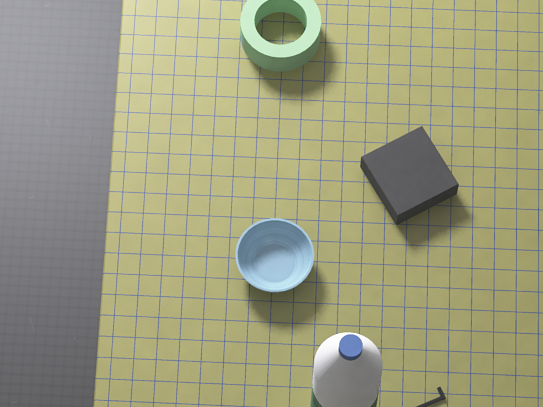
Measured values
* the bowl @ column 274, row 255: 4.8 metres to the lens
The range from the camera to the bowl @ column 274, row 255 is 4.8 metres.
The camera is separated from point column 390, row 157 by 4.8 metres.
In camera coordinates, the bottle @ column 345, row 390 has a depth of 4.4 metres.
